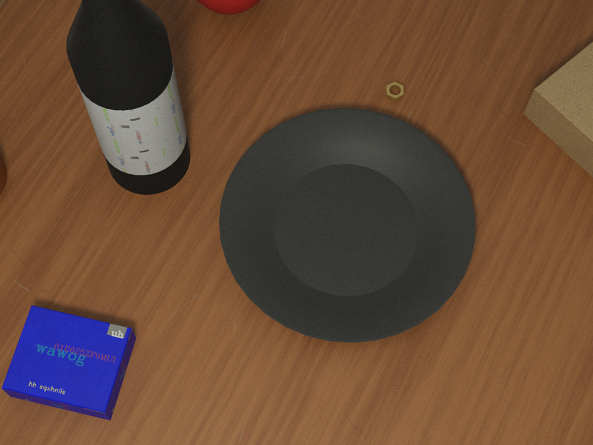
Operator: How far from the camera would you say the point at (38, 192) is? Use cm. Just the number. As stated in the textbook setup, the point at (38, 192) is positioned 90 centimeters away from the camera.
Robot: 90
